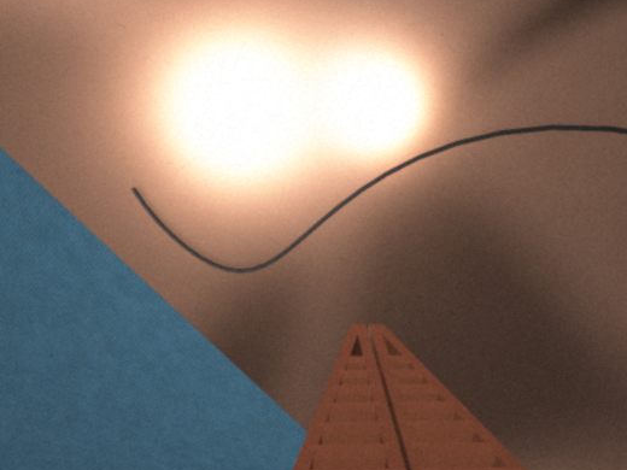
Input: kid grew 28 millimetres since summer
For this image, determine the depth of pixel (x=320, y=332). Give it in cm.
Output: Around 34.5 centimetres
